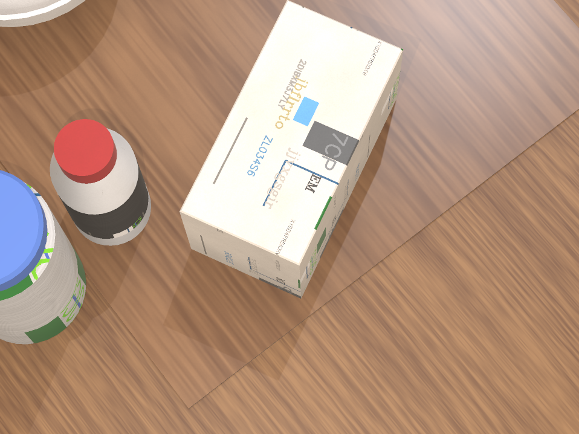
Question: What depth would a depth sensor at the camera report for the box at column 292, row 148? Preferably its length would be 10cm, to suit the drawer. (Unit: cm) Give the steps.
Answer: Physical size ≈ 14.6 cm
Endpoints: (234, 267), (349, 26)
Size in the image = sqrt((349 - 234)^2 + (267 - 26)^2) = 267 px
Focal length ≈ 1530 px
Depth = focal length * physical size / size in the image = 1530 * 14.6 / 267 = 83.7 cm
